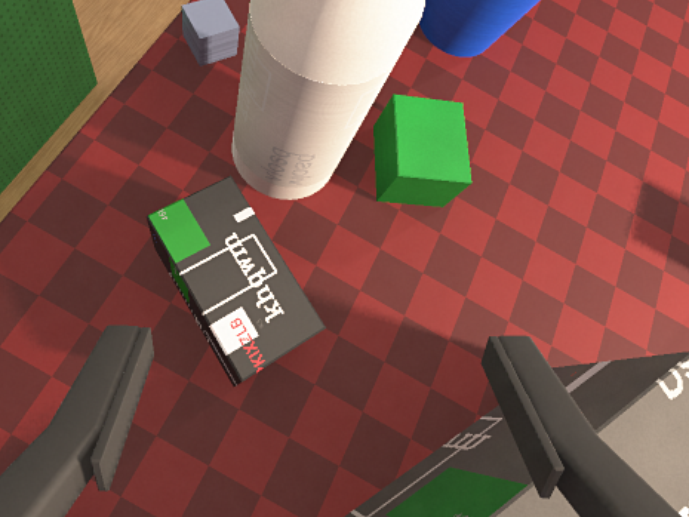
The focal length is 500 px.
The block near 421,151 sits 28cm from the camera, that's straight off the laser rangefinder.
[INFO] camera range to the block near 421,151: 28cm
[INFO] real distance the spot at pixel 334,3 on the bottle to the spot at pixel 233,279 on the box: 12cm
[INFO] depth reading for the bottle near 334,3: 16cm
